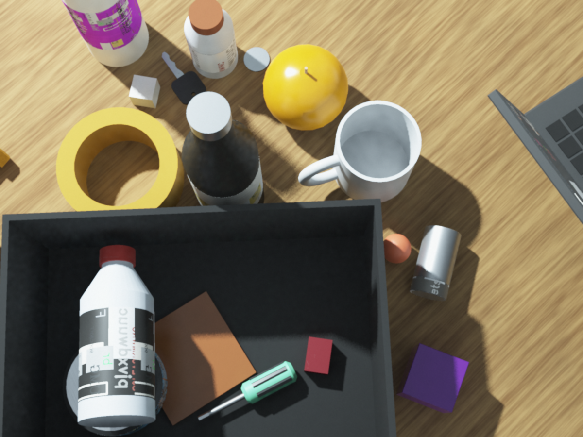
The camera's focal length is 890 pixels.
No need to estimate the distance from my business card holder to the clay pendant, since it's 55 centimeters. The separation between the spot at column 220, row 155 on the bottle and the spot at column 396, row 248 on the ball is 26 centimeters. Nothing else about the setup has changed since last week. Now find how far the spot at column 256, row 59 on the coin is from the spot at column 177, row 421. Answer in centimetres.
It comes to 42 centimeters.

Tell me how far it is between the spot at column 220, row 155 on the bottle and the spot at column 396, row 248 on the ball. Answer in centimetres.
You said it's 26 centimeters.

